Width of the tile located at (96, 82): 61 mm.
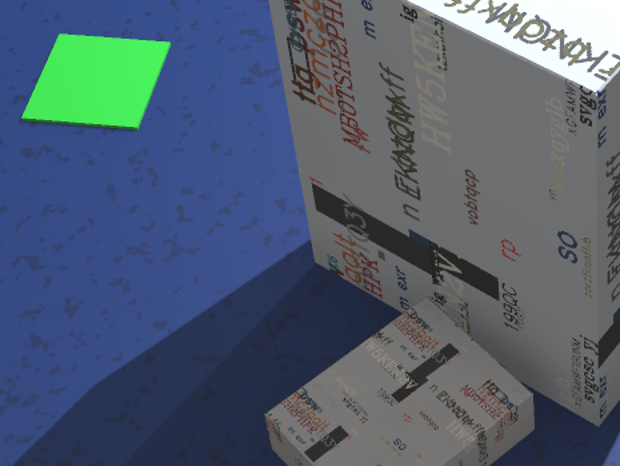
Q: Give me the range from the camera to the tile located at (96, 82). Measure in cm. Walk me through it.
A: Actual size: about 6.1 cm (from the question)
Edges: (41, 77), (154, 86)
Size in pixels = sqrt((154 - 41)^2 + (86 - 77)^2) = 113 px
Focal length: about 1830 px
Distance from the camera = focal length * actual size / size in pixels = 1830 * 6.1 / 113 = 98.8 cm
